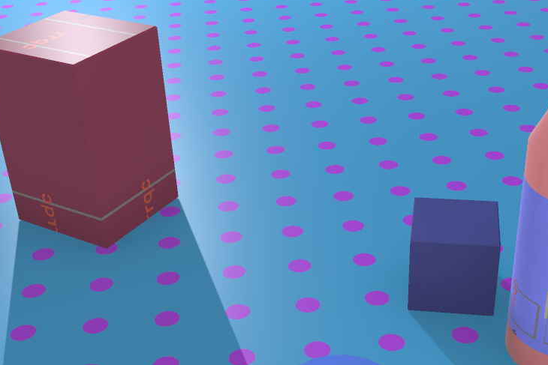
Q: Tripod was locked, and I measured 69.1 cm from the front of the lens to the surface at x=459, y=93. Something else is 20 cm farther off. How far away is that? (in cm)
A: 89.1
